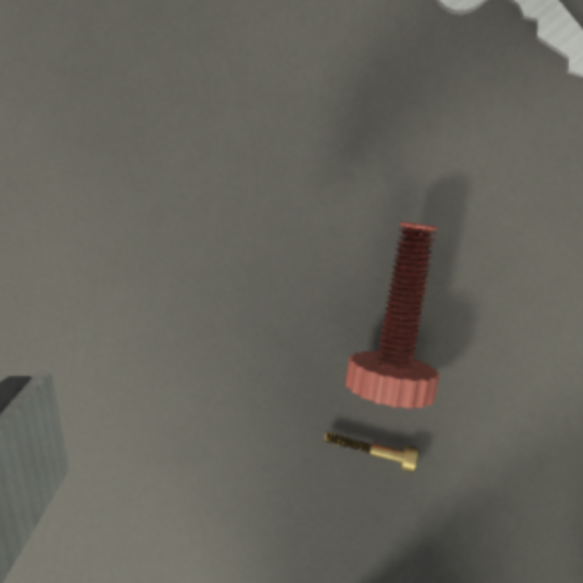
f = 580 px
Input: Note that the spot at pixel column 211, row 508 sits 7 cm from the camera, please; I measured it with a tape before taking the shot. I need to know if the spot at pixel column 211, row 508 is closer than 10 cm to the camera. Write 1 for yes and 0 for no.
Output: 1
